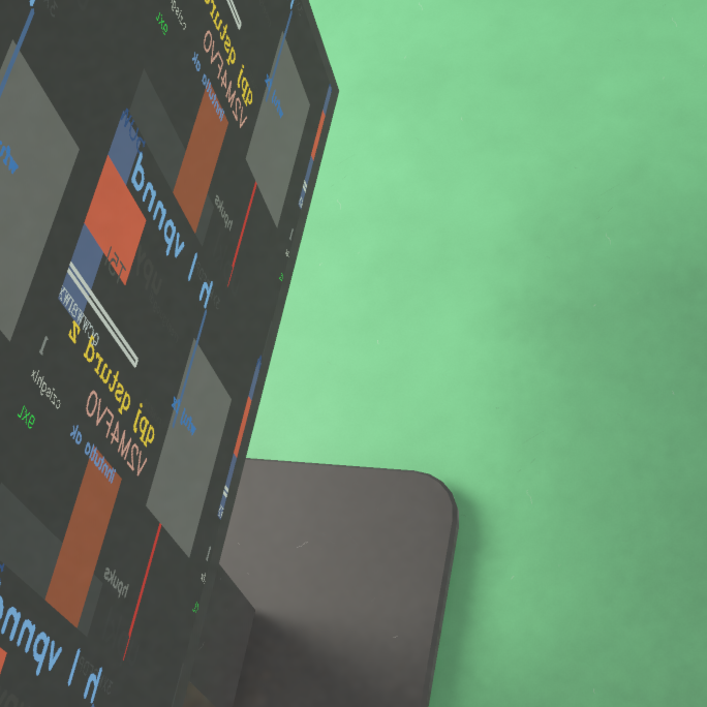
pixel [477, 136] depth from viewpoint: 776mm
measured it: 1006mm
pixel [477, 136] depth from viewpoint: 1006mm
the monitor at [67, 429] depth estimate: 560mm
